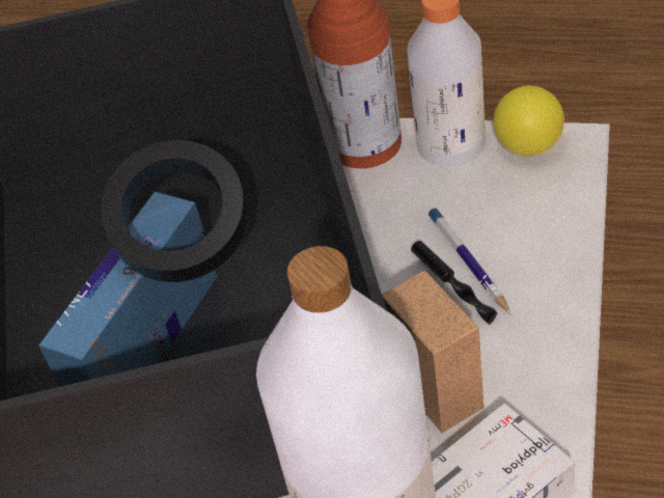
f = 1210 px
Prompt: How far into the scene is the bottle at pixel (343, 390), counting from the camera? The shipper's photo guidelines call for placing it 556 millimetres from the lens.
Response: Its depth is about 617 millimetres.

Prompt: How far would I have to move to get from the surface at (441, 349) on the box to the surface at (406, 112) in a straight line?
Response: The distance is about 1457 millimetres.

